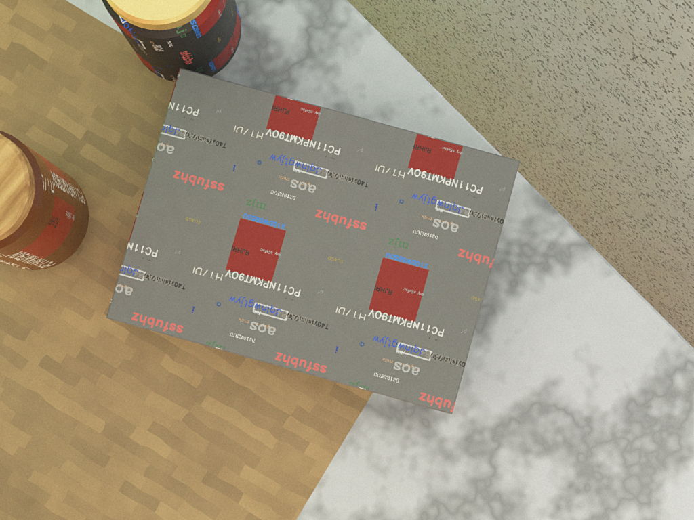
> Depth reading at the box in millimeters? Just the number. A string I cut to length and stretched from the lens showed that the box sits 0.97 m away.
970
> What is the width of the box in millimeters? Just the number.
278
